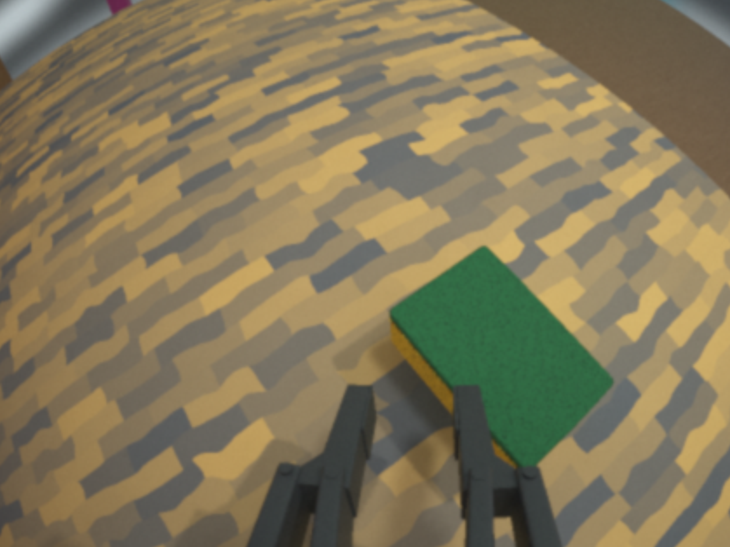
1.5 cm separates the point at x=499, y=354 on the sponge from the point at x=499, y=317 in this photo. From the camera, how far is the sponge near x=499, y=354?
roughly 14 cm
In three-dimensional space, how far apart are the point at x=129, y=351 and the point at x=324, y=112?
roughly 19.5 cm
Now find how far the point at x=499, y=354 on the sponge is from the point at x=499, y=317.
1.5 cm
